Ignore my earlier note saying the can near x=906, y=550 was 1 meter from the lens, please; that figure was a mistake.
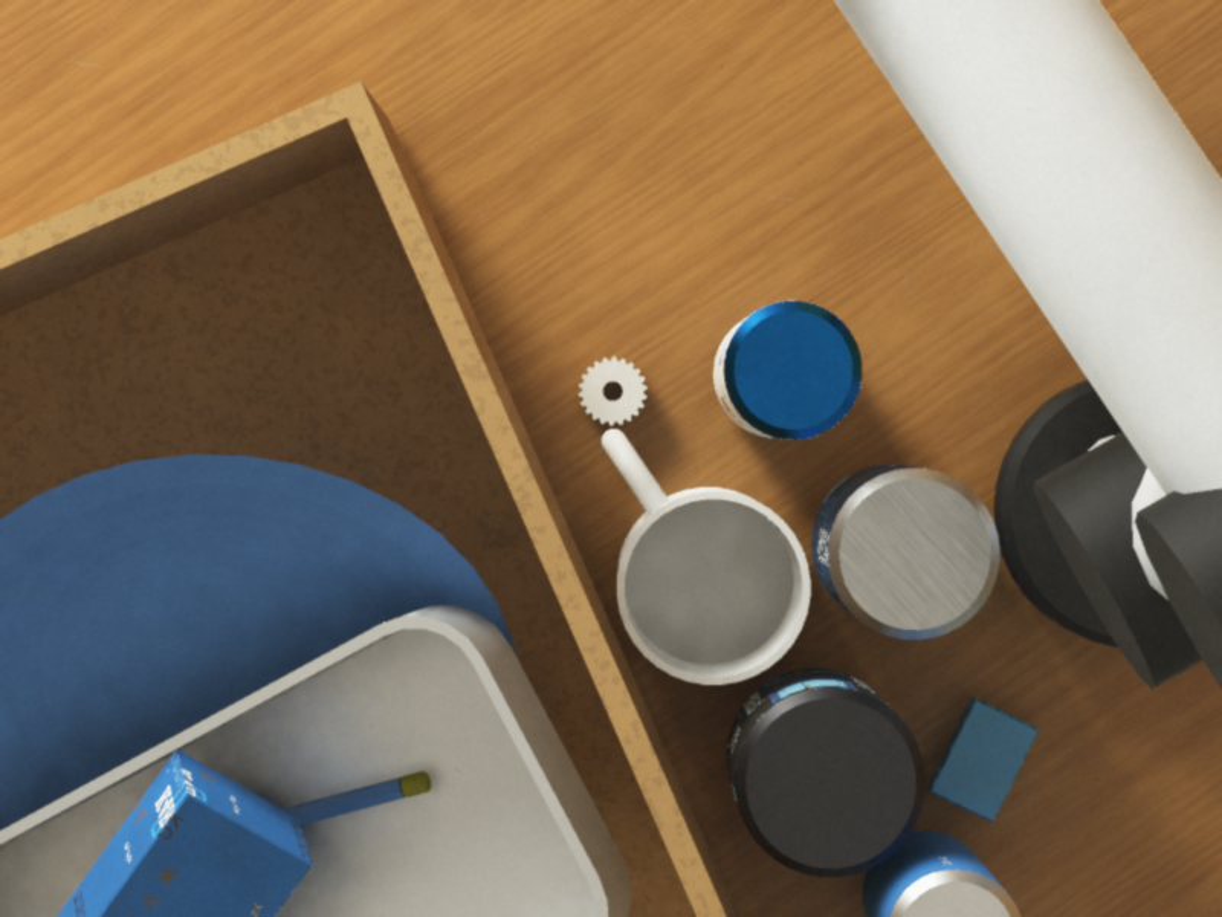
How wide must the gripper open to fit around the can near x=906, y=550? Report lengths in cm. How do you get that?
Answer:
Depth ~ 134.6 cm
Opposite edges: (884, 633), (925, 470)
Span in the image = sqrt((925 - 884)**2 + (633 - 470)**2) = 168 px
Focal length ~ 3510 px
Physical span = depth * span in the image / focal length = 134.6 * 168 / 3510 = 6.4 cm
